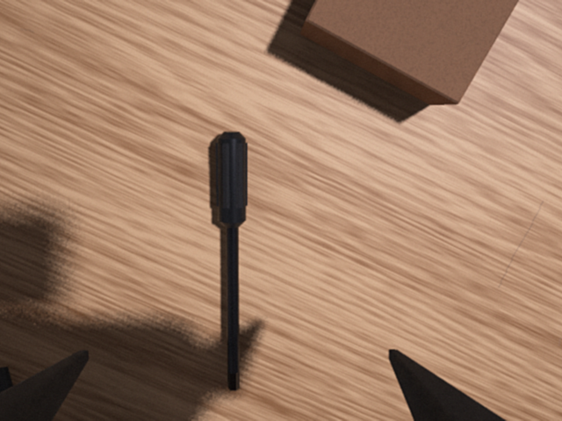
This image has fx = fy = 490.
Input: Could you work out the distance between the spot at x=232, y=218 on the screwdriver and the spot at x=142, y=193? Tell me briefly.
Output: I get 1.9 inches.
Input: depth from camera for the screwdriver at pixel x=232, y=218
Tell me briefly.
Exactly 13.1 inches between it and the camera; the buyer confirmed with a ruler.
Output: Using the given value, 13.1 inches.
